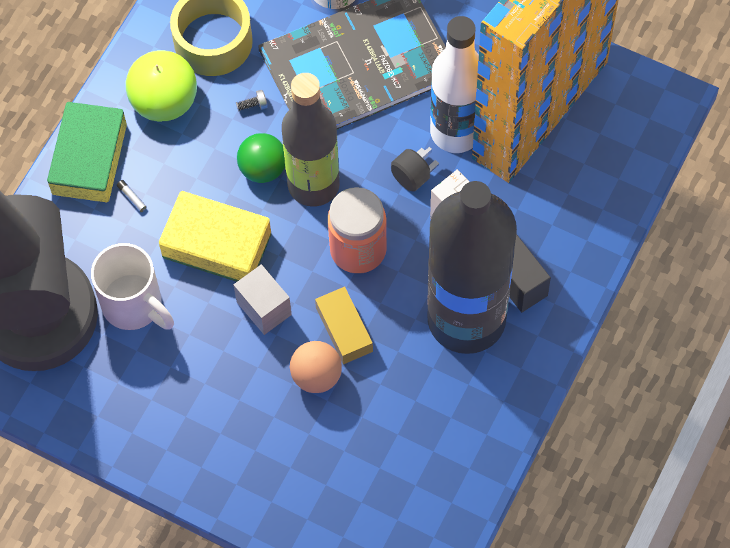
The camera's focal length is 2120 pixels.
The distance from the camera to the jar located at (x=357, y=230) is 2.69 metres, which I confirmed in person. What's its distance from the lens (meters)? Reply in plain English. That's 2.69 metres.
